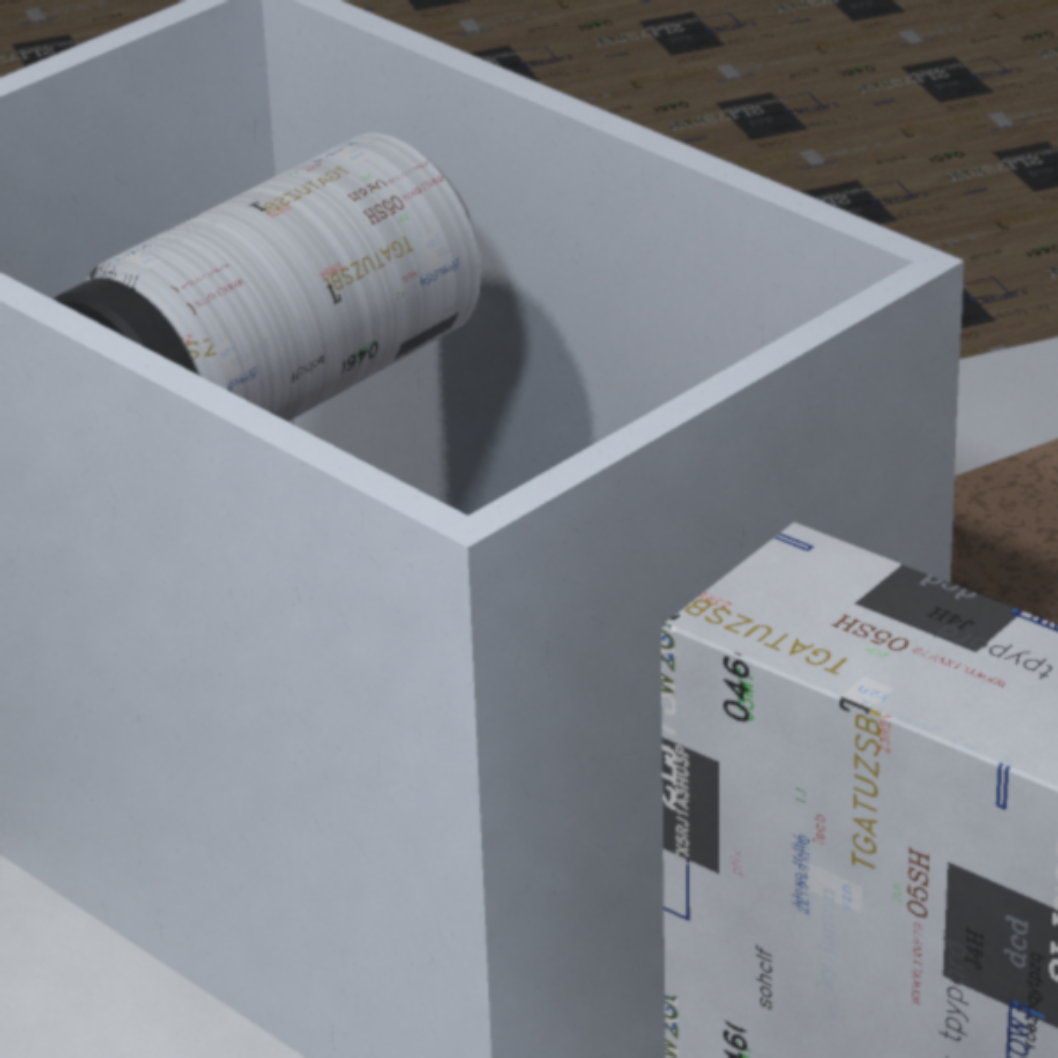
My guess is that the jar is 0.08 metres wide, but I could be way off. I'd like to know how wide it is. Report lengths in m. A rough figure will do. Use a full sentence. The jar measures 0.07 metres across.
